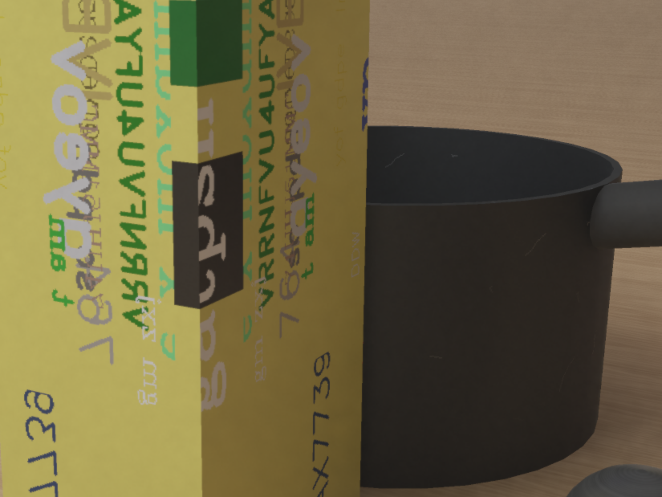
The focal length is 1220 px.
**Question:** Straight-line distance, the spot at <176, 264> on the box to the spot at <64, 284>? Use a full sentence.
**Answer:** The spot at <176, 264> on the box and the spot at <64, 284> are 3.6 centimetres apart.

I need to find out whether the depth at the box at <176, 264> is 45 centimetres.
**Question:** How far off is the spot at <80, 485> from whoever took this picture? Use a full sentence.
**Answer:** The z-distance from the camera to the spot at <80, 485> is 32.1 centimetres.

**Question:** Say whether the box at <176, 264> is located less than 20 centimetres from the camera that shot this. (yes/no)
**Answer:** no

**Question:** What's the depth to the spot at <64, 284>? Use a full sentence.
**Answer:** The depth of the spot at <64, 284> is 30.9 centimetres.

